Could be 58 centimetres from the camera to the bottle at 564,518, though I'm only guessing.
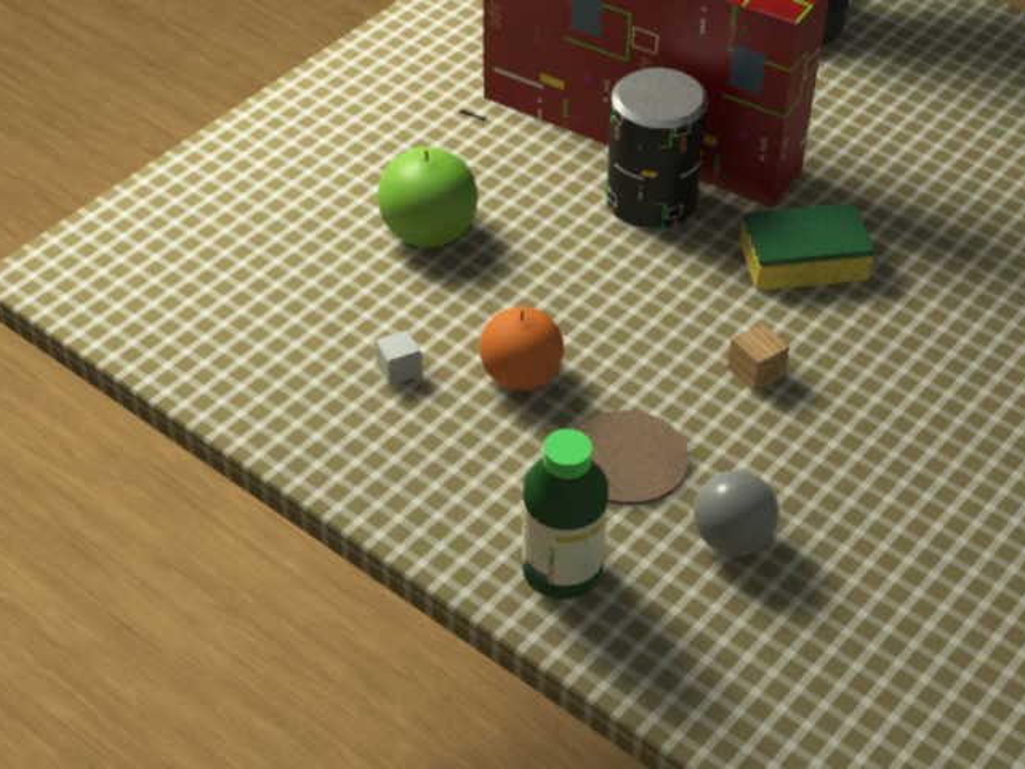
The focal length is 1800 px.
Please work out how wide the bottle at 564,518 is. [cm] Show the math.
Depth: about 113.9 cm
Edge pixels: (522, 514), (606, 514)
Size in the image = 606 - 522 = 84 px
True size = depth * size in the image / focal length = 113.9 * 84 / 1800 = 5.3 cm
